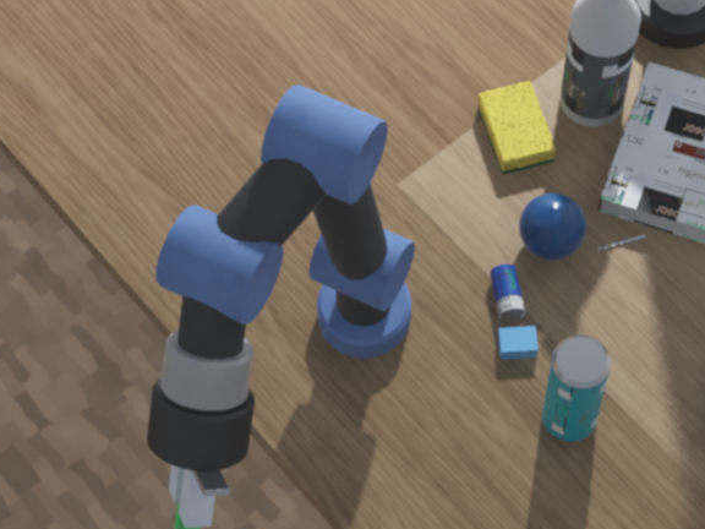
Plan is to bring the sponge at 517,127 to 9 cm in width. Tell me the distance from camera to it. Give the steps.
Real span ≈ 6.1 cm
Edges: (488, 137), (544, 117)
Span in the image = √((544 − 488)² + (137 − 117)²) = 59 px
Focal length ≈ 1820 px
Depth = focal length × real span / span in the image = 1820 × 6.1 / 59 = 188.2 cm
